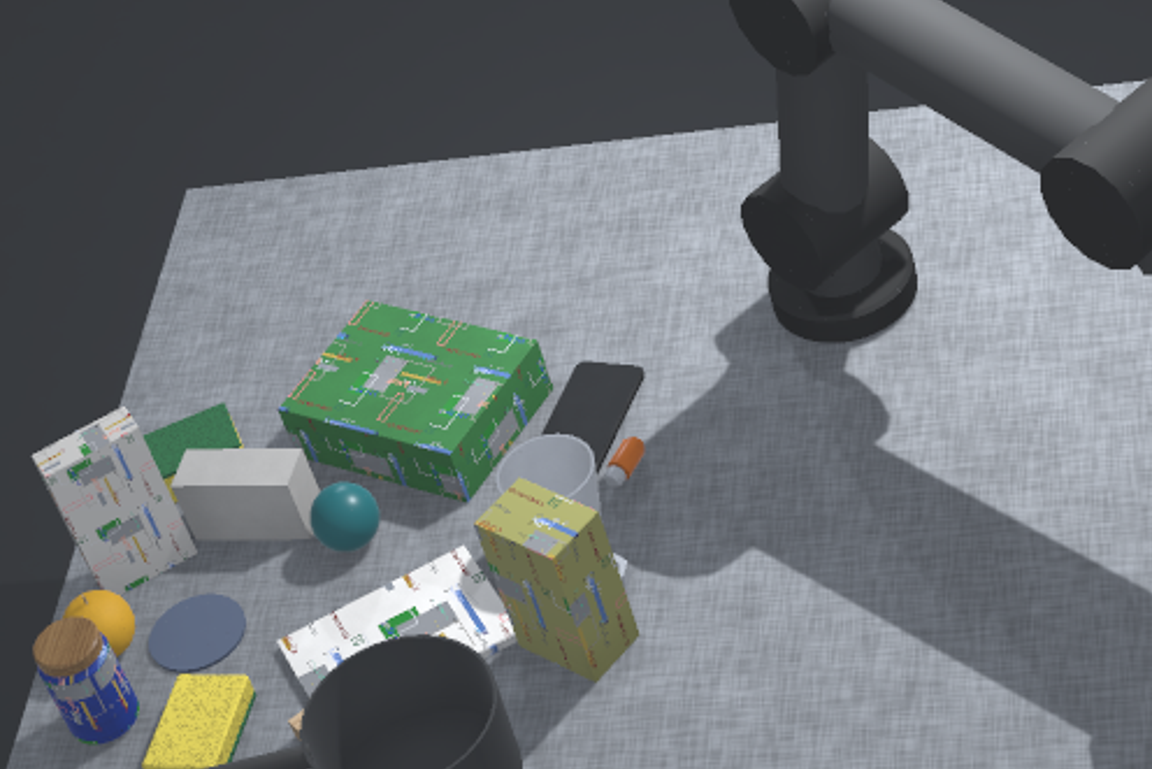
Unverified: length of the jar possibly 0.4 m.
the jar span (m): 0.1
